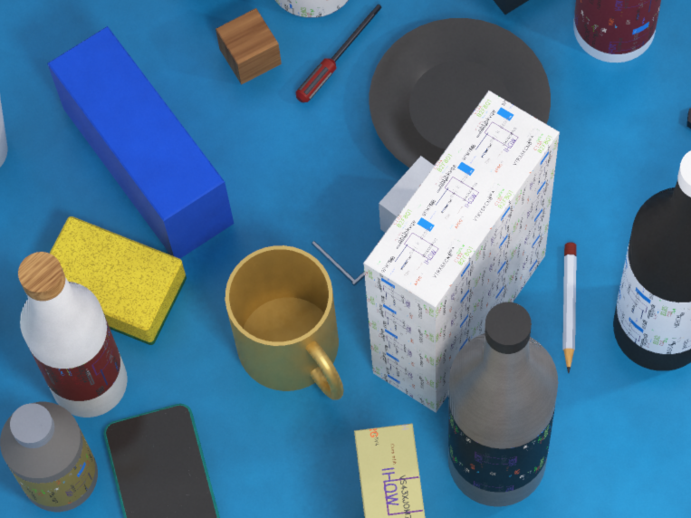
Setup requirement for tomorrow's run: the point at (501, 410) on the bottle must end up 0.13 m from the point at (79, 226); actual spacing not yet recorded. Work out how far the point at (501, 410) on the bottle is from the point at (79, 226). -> 0.42 m
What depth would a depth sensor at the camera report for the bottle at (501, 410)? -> 1.52 m
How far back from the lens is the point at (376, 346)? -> 1.68 m
